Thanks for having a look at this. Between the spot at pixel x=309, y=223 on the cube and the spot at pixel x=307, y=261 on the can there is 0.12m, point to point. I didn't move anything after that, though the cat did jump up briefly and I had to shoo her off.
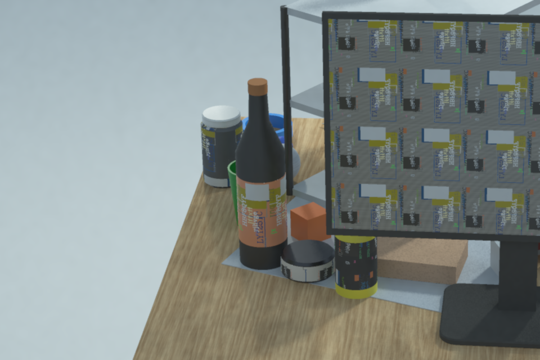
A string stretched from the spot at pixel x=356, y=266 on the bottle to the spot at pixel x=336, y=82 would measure 0.32m.
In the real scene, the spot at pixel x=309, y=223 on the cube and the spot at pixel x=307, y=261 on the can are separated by 0.12m, point to point.
